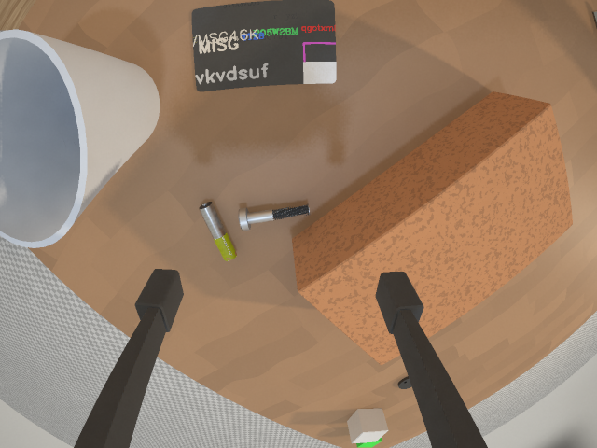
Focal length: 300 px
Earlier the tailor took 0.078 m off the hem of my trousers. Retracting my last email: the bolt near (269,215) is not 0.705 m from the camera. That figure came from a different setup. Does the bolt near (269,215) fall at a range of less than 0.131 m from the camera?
No
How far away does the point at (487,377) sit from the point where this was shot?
Roughly 0.361 m
